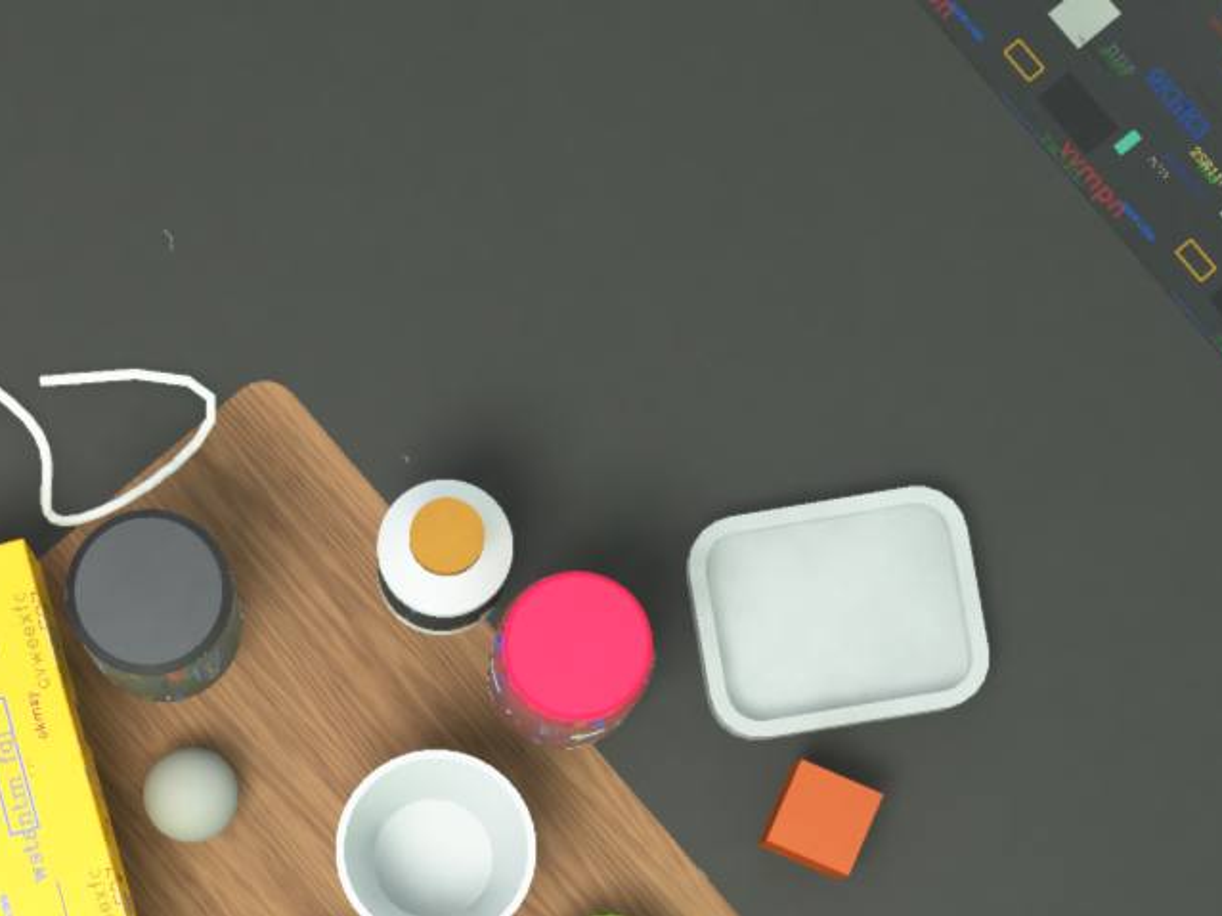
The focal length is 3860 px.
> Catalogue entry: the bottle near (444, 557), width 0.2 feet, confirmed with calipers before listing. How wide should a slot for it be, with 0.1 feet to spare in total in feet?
0.3
